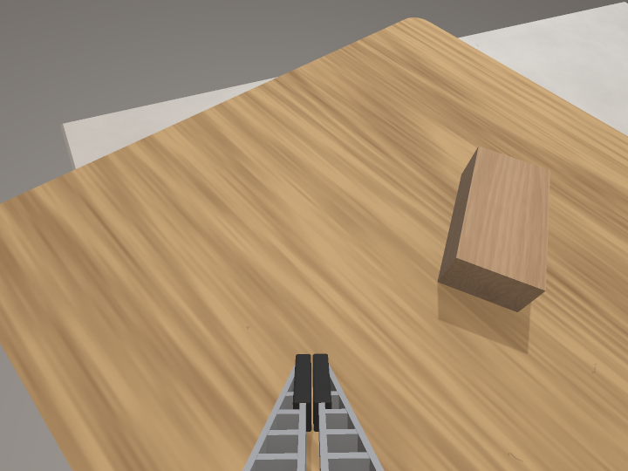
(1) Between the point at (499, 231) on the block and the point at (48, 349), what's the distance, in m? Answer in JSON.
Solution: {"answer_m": 0.227}
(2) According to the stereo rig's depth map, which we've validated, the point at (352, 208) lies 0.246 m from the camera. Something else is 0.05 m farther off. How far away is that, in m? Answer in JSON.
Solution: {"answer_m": 0.296}
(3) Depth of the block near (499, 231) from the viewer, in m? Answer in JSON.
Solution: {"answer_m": 0.214}
